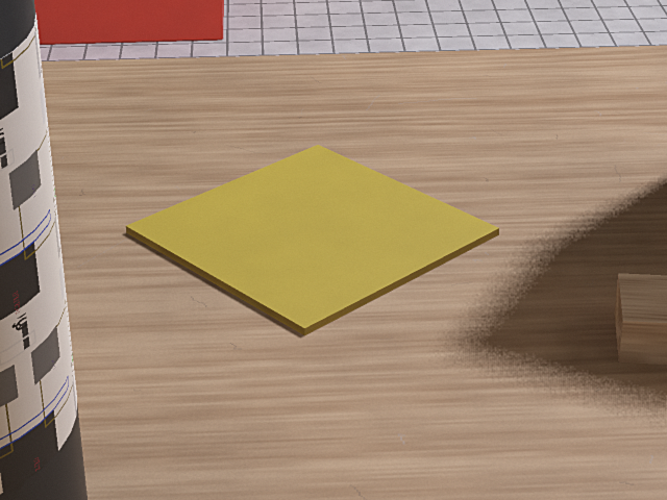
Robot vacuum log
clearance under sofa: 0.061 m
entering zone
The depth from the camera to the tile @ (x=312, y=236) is 0.595 m.
